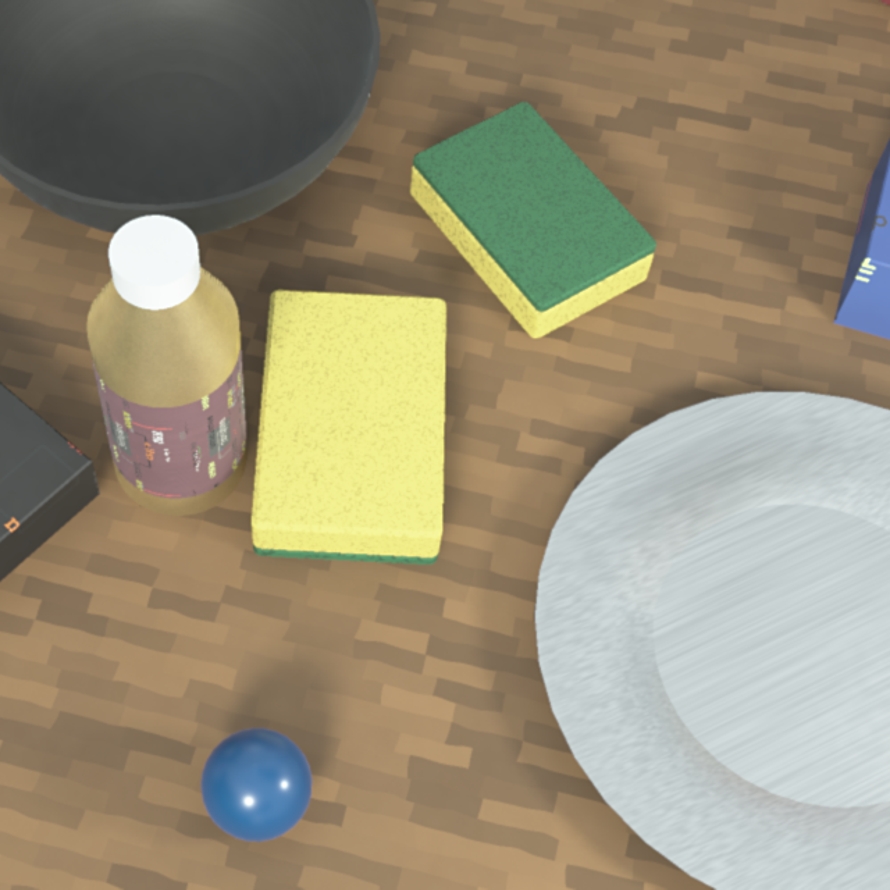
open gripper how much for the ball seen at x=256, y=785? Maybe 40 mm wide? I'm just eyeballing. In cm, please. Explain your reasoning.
Distance ≈ 56.2 cm
Edge pixels: (216, 824), (295, 745)
Size in pixels = sqrt((295 - 216)^2 + (824 - 745)^2) = 112 px
Focal length ≈ 1600 px
Physical size = distance * size in pixels / focal length = 56.2 * 112 / 1600 = 3.9 cm
